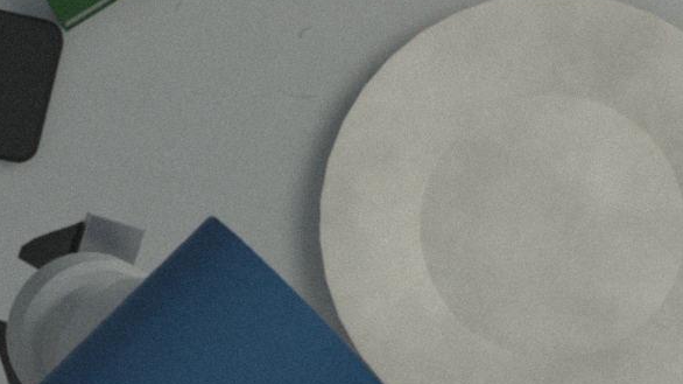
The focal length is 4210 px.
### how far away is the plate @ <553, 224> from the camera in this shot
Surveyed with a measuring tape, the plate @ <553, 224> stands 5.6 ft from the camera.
5.6 ft

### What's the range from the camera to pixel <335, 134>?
5.6 ft

